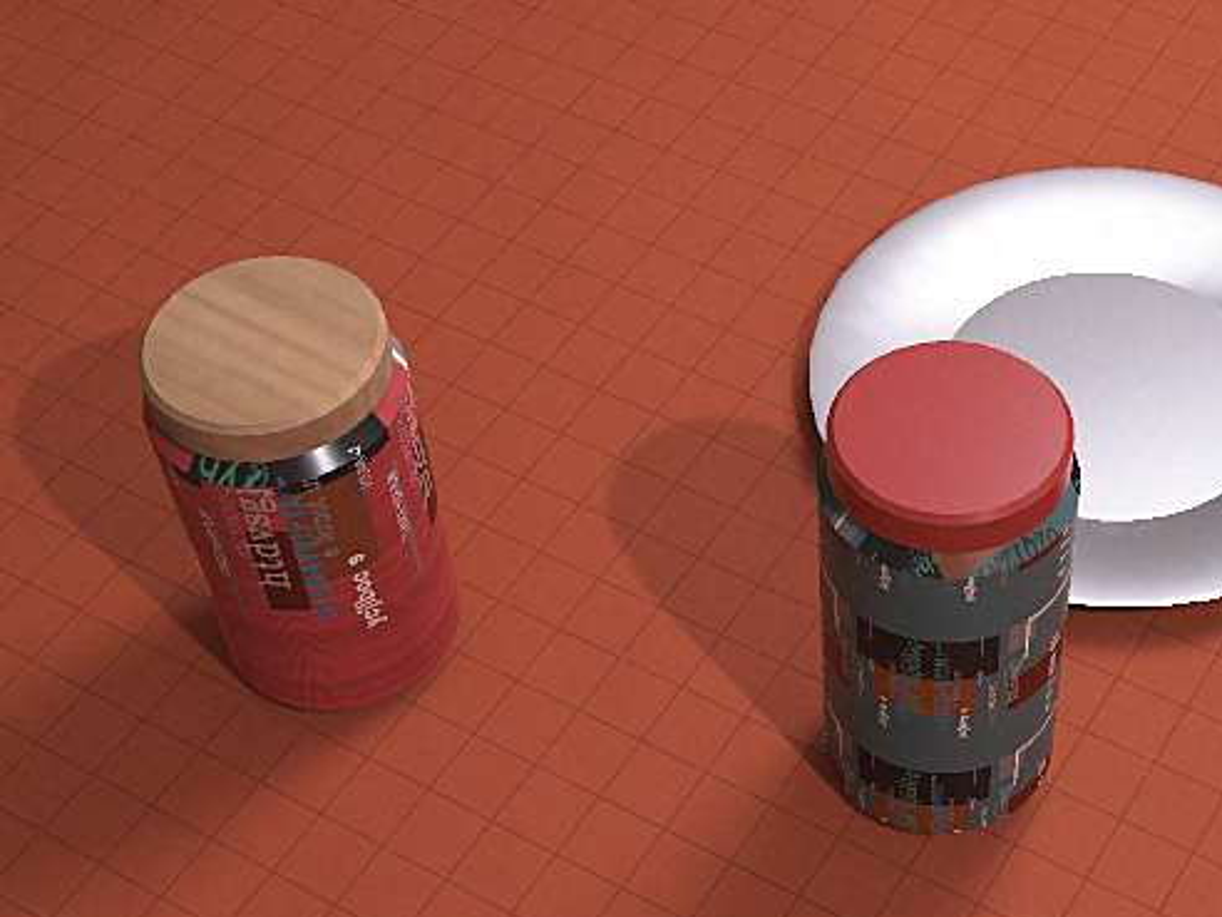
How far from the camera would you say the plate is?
Estimated at 0.795 m.

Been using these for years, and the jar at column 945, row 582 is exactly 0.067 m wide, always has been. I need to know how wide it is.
0.067 m wide.

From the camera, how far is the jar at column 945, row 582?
The camera is 0.585 m from the jar at column 945, row 582.

